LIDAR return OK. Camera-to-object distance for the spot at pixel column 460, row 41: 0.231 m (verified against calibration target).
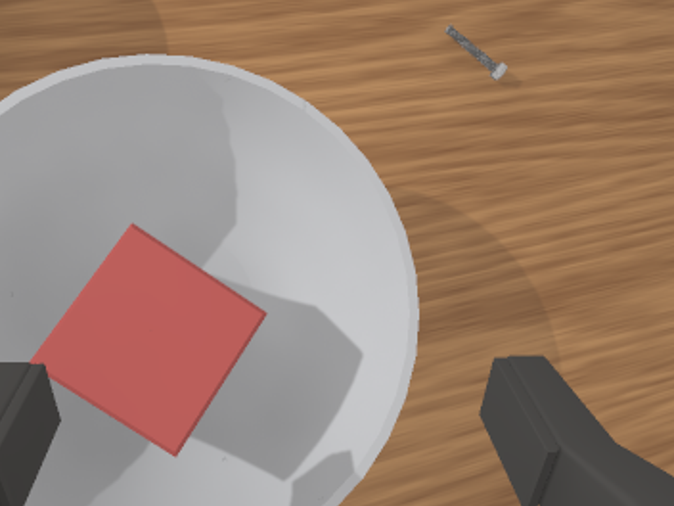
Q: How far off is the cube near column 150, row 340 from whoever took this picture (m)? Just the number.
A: 0.131
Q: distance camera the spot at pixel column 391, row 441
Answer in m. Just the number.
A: 0.198
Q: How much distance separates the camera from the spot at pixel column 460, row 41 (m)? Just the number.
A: 0.231
